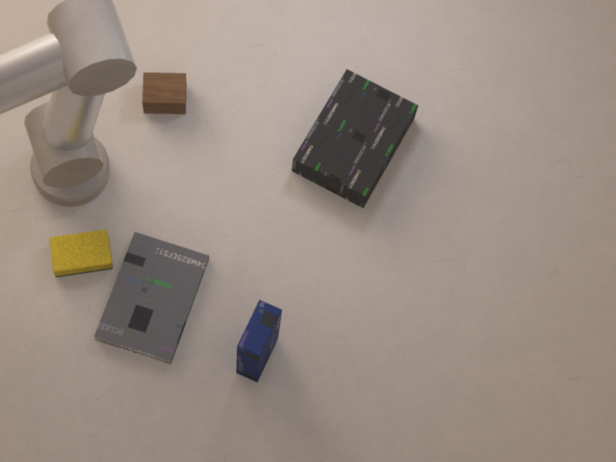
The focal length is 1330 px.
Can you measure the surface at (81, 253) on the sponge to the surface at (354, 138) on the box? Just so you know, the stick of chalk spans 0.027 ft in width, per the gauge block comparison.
around 1.8 ft

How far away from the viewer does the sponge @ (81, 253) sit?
around 7.8 ft

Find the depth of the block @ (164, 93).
around 8.1 ft

